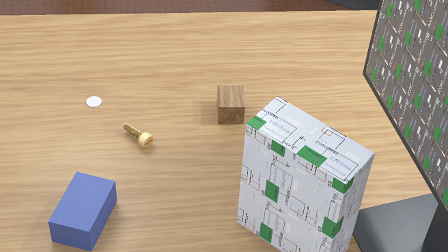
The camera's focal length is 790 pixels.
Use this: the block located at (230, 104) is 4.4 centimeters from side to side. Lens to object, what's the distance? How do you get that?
Physical size = 4.4 cm (given)
Edge pixels: (216, 104), (244, 104)
Size in pixels = 244 - 216 = 28 px
Distance from the camera = focal length × physical size / size in pixels = 790 × 4.4 / 28 = 124.1 cm
